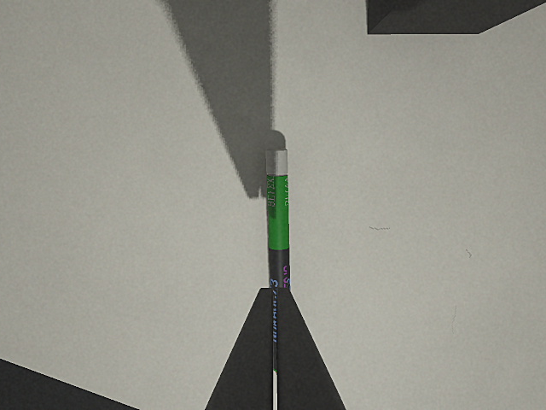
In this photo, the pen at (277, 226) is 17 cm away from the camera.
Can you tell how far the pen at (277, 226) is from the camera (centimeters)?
17 cm.
